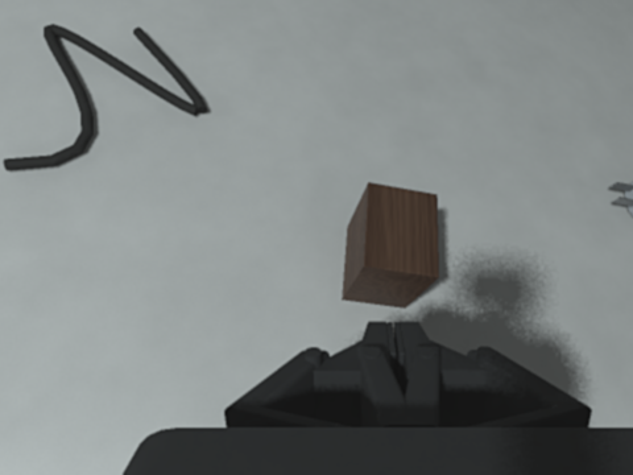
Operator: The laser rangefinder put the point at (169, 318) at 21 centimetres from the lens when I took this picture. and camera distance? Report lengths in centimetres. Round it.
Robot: Measured from the camera, the point at (169, 318) is 21 centimetres away.
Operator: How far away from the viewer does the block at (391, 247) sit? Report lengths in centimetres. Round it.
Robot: The z-distance from the camera to the block at (391, 247) is 19 centimetres.
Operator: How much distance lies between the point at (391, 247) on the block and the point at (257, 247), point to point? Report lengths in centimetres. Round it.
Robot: In the real scene, the point at (391, 247) on the block and the point at (257, 247) are separated by 7 centimetres, point to point.
